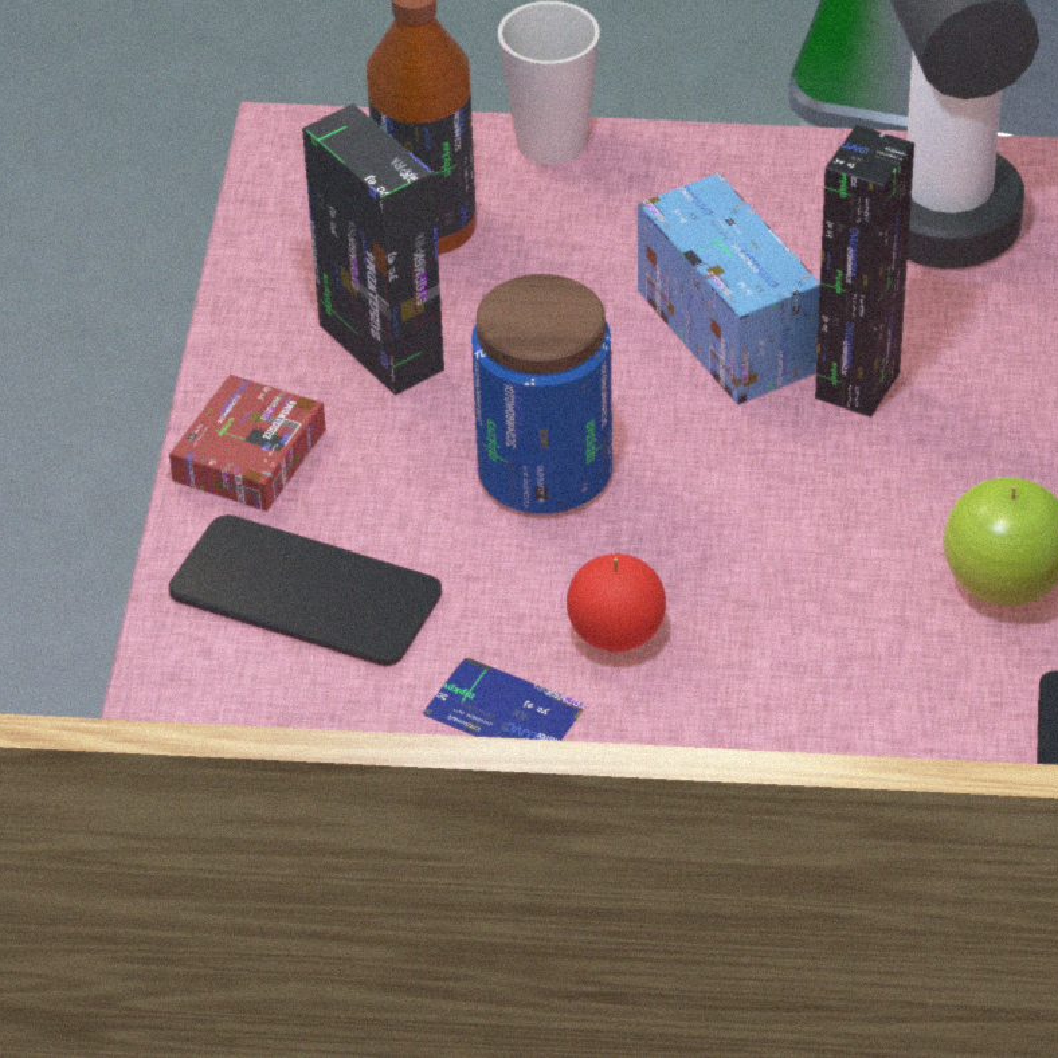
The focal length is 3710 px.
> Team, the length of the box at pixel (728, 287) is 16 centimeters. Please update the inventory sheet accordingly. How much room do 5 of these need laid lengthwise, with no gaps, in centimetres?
80 centimeters
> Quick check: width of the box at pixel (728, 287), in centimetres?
10 centimeters
